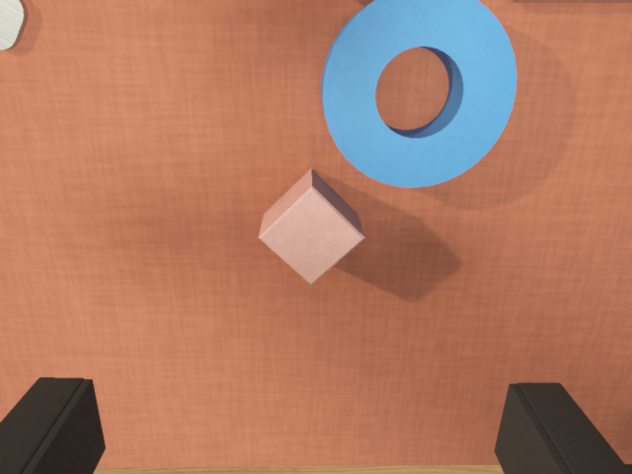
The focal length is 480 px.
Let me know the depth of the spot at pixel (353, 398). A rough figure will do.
approximately 25 cm
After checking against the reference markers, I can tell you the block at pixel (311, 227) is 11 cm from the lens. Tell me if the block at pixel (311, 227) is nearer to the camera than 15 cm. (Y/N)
Y
